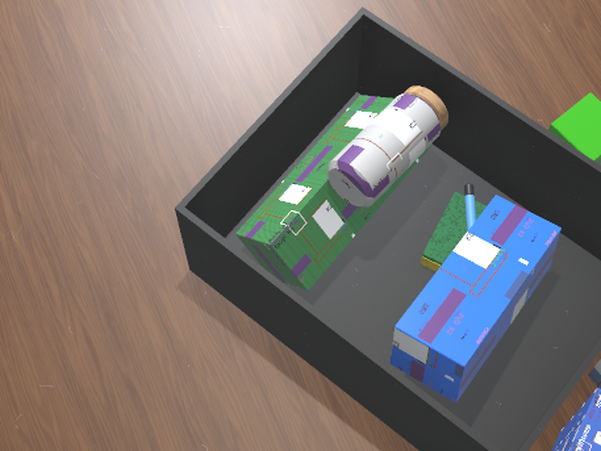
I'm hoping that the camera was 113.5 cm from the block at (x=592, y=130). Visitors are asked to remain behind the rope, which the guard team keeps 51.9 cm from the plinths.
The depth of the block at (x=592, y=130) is 129.4 cm.
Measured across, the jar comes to 5.9 cm.
